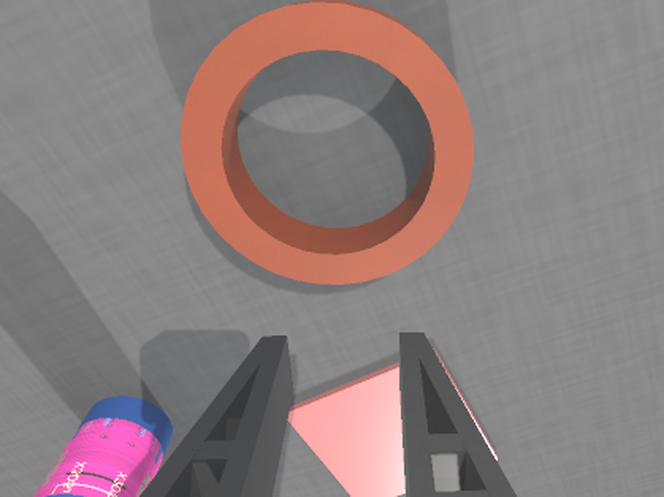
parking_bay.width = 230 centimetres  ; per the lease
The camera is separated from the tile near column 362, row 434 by 28 centimetres.
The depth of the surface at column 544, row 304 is 24 centimetres.
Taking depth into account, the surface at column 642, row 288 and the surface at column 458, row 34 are 15 centimetres apart.
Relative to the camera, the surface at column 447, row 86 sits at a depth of 17 centimetres.
